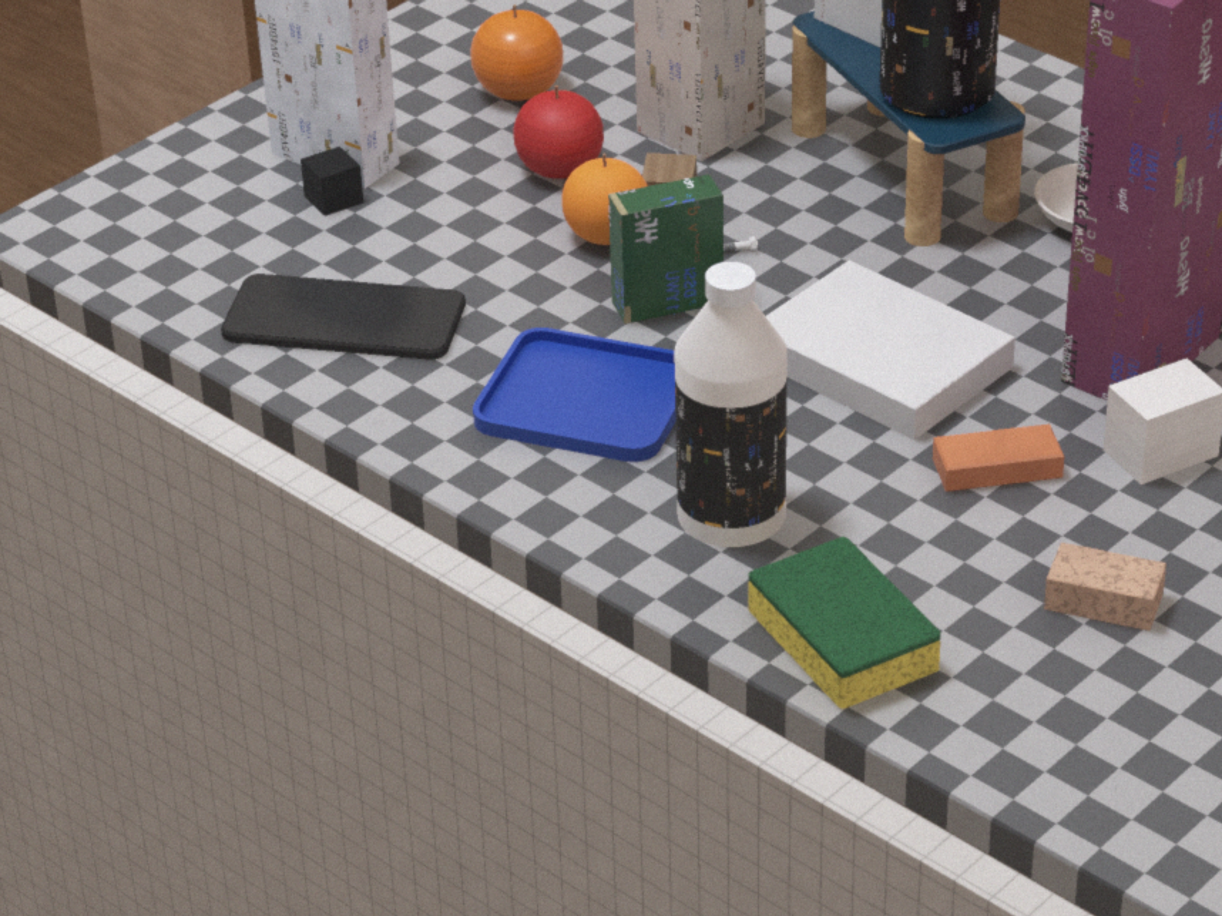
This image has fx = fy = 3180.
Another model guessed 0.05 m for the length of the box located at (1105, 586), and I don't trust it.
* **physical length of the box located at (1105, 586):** 0.07 m
